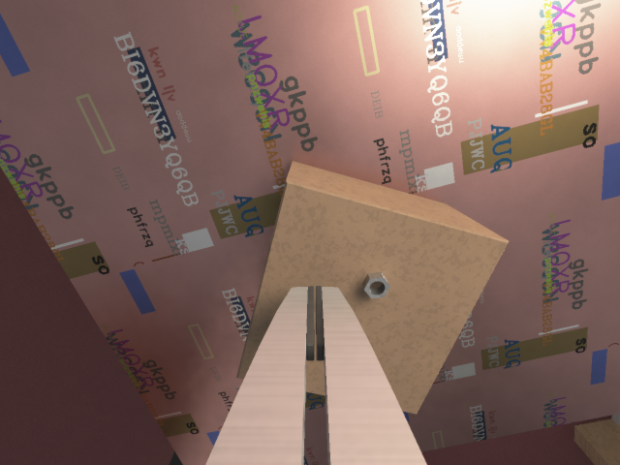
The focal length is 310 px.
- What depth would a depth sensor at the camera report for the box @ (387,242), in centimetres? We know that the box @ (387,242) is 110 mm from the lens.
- 11 cm
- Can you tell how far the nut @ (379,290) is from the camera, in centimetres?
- 11.5 cm
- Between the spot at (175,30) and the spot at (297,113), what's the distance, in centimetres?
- 6.3 cm
